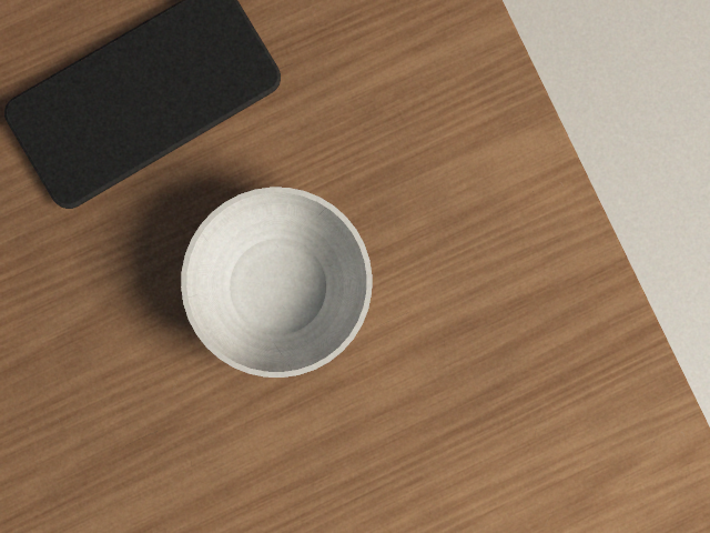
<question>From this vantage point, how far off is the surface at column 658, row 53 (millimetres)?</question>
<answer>1853</answer>
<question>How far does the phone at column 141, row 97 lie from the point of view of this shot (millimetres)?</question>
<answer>867</answer>
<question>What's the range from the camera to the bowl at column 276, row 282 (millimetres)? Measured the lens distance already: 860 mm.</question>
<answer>860</answer>
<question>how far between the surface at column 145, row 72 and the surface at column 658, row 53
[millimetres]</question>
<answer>1103</answer>
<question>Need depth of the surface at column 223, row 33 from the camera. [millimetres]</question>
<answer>867</answer>
